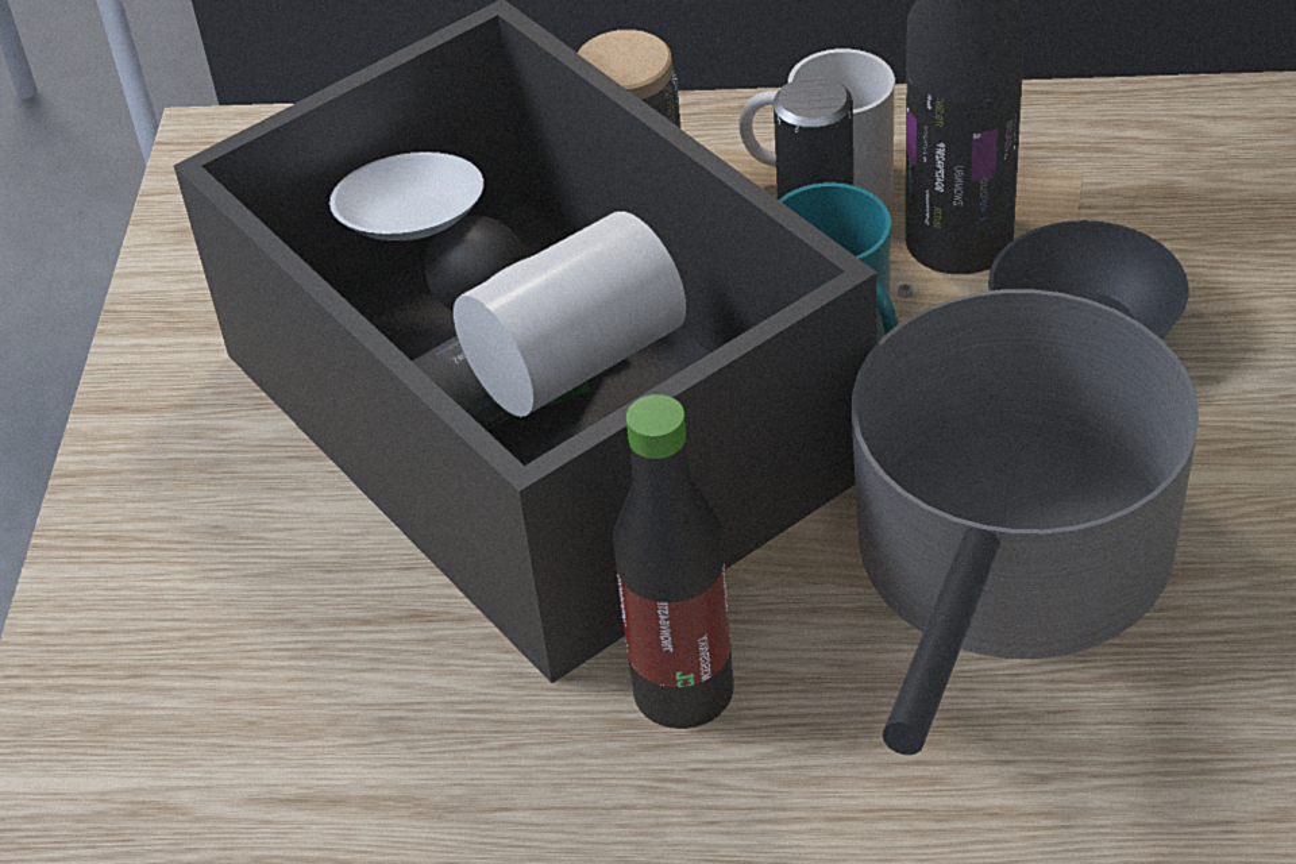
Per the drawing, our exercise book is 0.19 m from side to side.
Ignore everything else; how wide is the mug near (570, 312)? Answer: 0.08 m, roughly.
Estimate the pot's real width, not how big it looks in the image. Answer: Just about 0.19 m.
